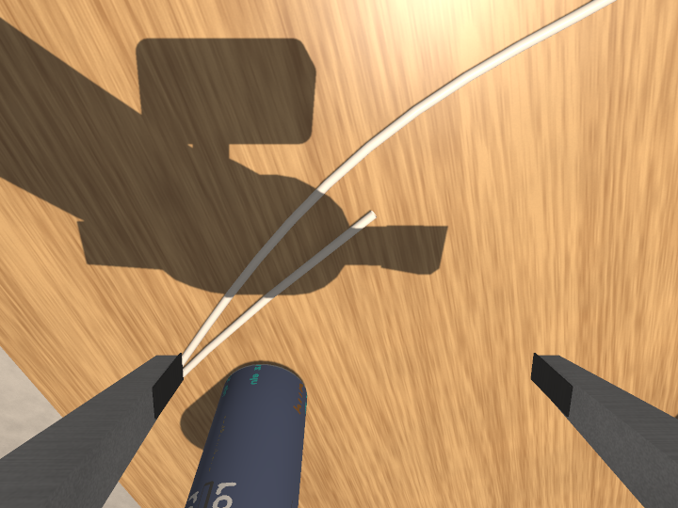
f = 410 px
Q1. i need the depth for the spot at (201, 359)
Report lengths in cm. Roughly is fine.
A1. 24

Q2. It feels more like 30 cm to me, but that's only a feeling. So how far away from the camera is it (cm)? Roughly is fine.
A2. 24

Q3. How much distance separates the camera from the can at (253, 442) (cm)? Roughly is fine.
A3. 20

